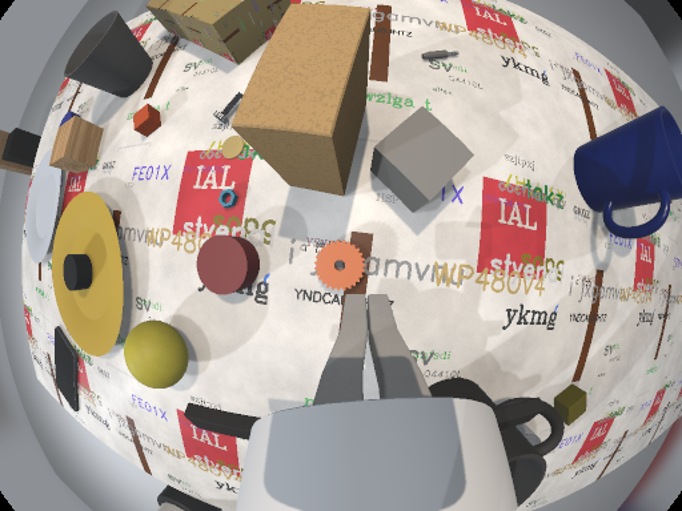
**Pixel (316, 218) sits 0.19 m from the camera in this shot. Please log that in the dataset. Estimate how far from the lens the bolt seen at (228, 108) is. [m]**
0.185 m.

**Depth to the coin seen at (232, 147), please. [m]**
0.192 m.

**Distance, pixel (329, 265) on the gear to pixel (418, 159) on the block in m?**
0.09 m.

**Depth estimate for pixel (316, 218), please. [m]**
0.19 m.

